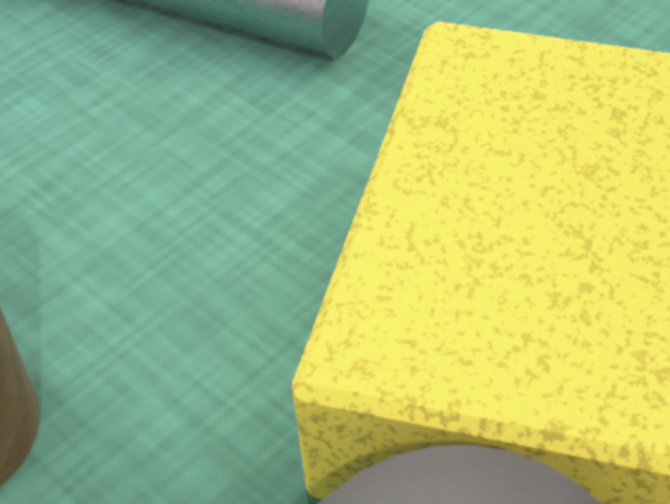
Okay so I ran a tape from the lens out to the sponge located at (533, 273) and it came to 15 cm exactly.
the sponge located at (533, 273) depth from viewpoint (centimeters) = 15
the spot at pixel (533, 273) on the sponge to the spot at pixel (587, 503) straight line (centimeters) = 3.8
